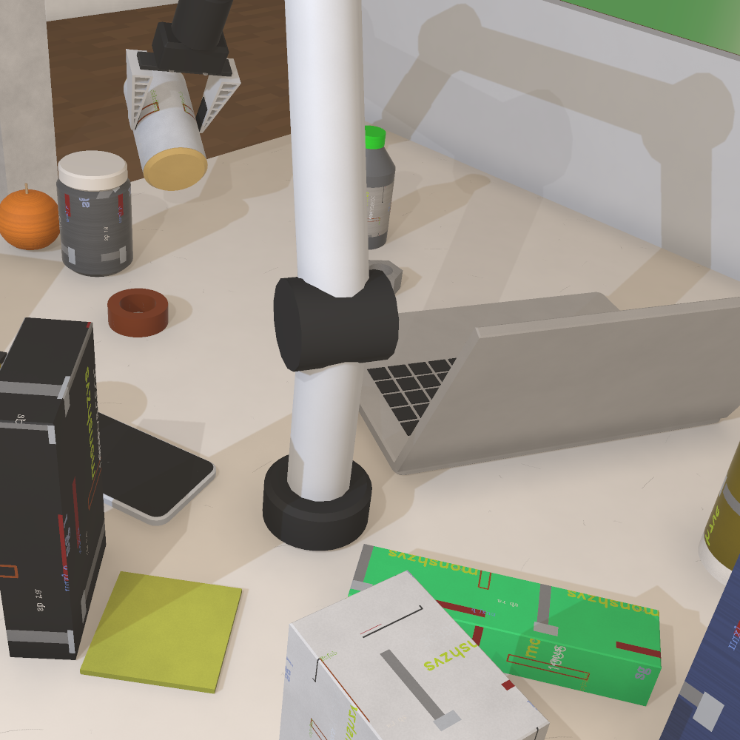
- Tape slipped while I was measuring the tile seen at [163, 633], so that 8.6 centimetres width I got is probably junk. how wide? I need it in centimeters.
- ~8 centimetres
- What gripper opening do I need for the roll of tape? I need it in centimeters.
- ~5.1 centimetres
